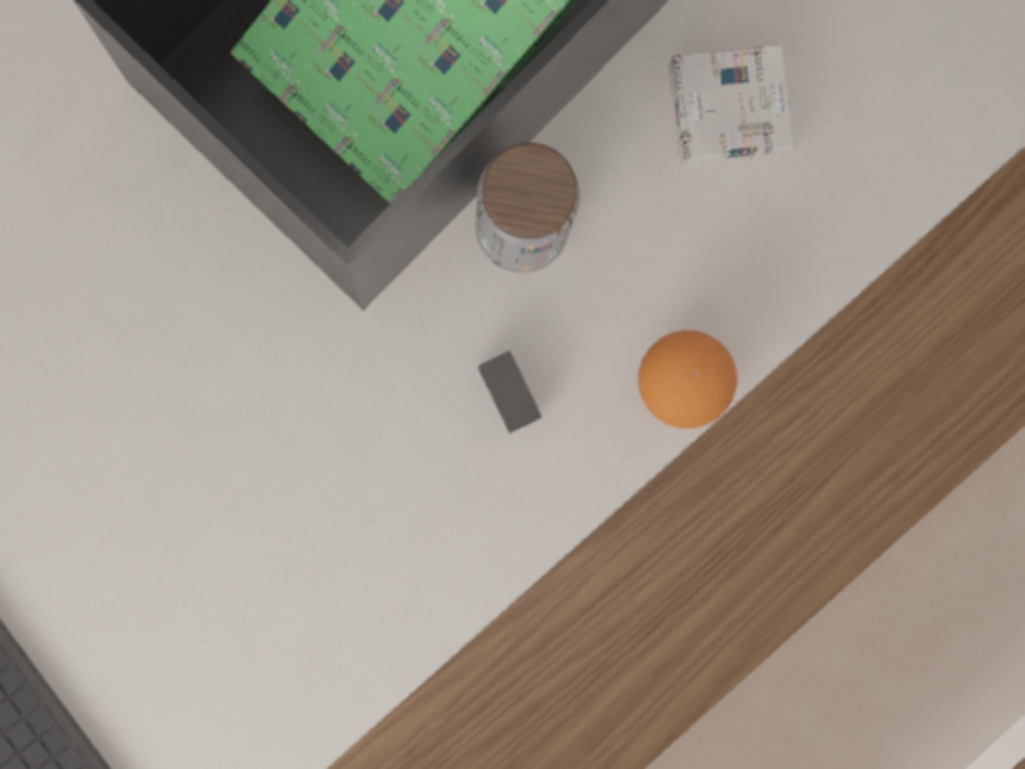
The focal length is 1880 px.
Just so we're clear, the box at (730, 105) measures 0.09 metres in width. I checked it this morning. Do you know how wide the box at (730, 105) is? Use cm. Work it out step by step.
Real size ≈ 9.0 cm (your figure)
There's nothing to calculate: the width is 9.0 cm.
